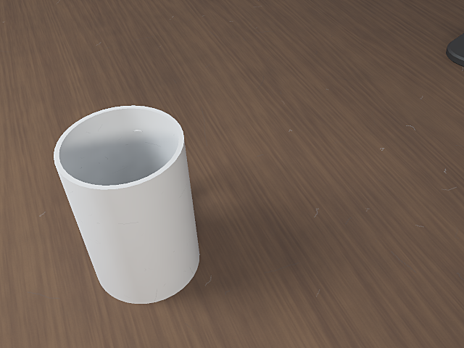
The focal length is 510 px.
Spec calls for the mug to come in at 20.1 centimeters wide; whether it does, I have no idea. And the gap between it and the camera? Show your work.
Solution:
True size ≈ 7.2 cm
Edges: (77, 225), (189, 183)
Size in pixels = √((189 - 77)² + (225 - 183)²) = 120 px
Depth = focal length · true size / size in pixels = 510 · 7.2 / 120 = 30.6 cm
